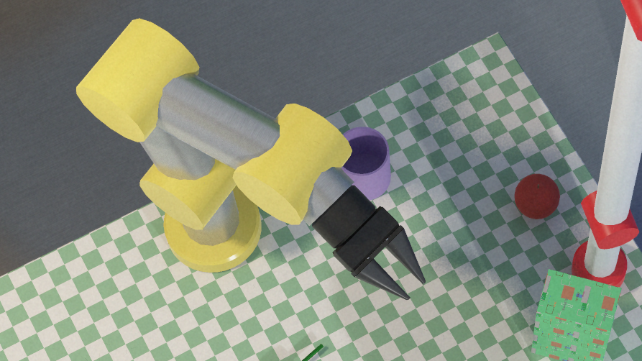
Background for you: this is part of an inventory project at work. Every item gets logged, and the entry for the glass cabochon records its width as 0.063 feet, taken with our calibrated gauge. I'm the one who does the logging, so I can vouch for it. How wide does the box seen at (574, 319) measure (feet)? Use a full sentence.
The width of the box seen at (574, 319) is 0.3 feet.

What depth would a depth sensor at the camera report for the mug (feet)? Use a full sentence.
The camera is separated from the mug by 8.4 feet.

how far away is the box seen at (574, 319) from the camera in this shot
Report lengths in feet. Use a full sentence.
In camera coordinates, the box seen at (574, 319) has a depth of 7.5 feet.

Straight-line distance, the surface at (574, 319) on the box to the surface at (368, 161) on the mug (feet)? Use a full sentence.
The distance from the surface at (574, 319) on the box to the surface at (368, 161) on the mug is 1.5 feet.

